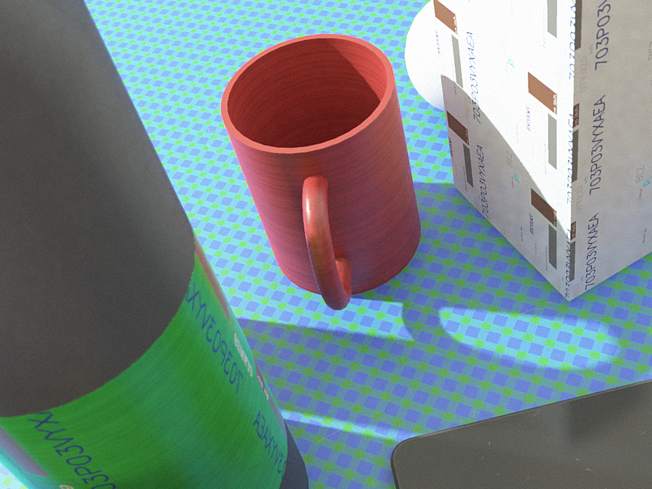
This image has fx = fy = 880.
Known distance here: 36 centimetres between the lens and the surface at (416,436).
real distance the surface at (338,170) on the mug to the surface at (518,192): 8 centimetres
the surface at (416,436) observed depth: 36 centimetres
